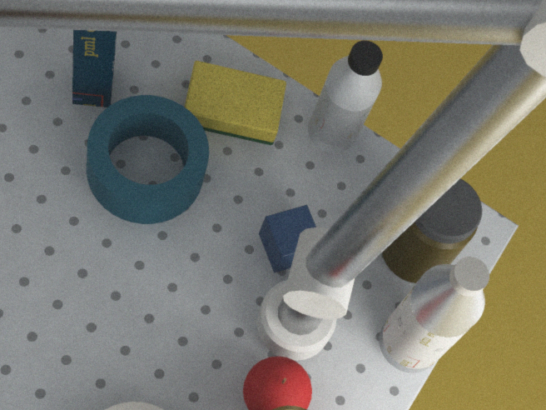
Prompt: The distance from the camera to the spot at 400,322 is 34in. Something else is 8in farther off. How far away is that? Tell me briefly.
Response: That would be 42in.

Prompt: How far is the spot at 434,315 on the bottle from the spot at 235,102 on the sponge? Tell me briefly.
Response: I get 10.4in.

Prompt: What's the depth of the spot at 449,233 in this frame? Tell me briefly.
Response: Depth: 34in.

